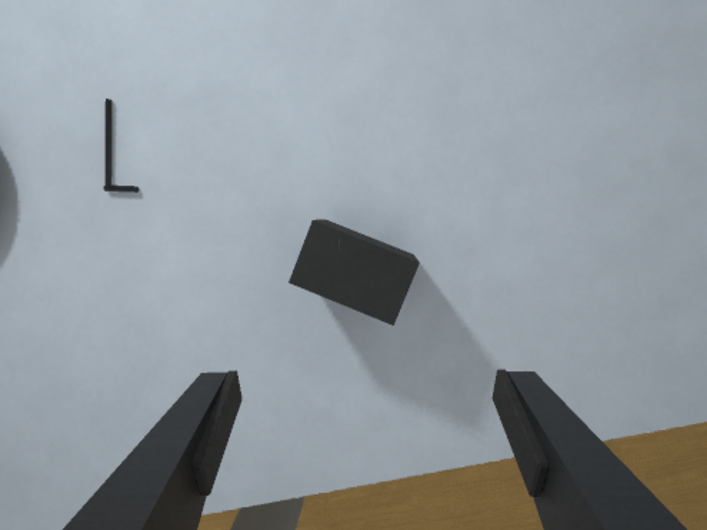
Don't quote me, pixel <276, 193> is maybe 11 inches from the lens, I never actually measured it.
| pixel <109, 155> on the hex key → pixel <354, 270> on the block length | 10 inches |
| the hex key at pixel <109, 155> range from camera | 14 inches |
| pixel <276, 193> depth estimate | 14 inches |
